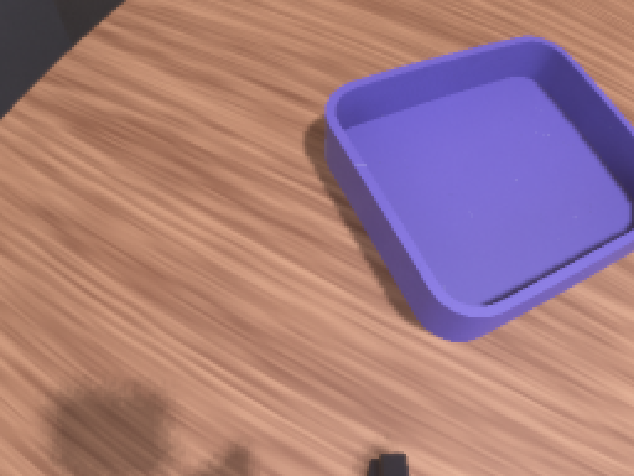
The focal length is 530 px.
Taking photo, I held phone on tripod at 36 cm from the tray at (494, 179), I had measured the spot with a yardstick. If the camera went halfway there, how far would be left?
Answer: 18 cm
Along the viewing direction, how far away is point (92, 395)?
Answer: 29.4 cm
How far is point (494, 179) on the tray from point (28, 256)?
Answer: 33.8 cm
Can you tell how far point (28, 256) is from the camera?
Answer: 33.9 cm
